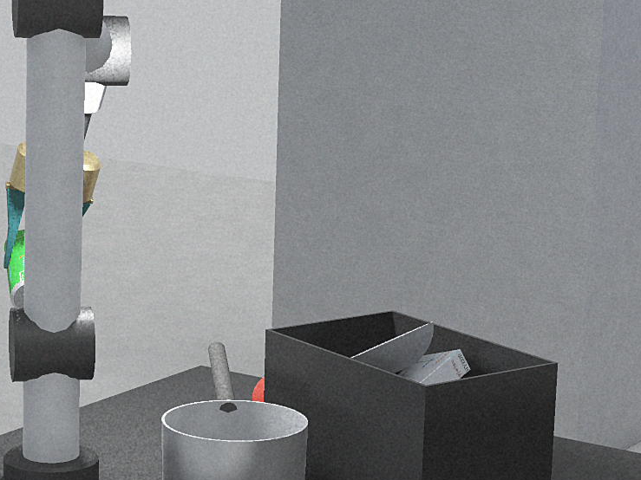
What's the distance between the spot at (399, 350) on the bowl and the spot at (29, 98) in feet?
roughly 1.7 ft

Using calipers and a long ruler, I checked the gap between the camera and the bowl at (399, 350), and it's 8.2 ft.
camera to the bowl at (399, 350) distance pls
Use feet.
It's 8.2 ft, as stated.

